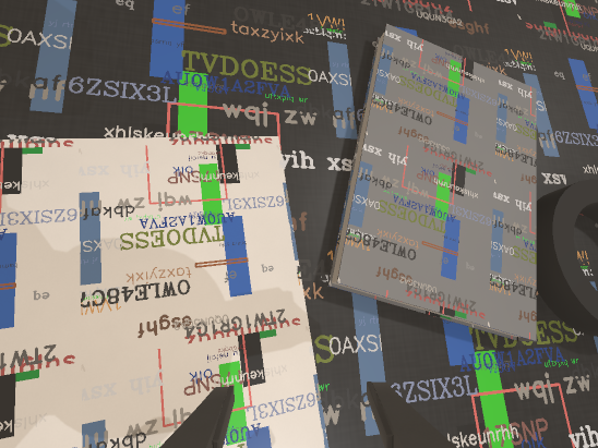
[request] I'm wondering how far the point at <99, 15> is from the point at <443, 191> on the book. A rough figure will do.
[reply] about 0.25 m
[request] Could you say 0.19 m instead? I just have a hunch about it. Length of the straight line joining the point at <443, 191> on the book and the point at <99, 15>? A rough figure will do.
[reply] about 0.25 m
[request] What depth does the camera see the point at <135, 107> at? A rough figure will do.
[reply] about 0.22 m
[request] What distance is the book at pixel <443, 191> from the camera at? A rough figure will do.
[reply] about 0.25 m
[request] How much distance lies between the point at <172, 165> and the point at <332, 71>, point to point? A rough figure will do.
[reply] about 0.13 m
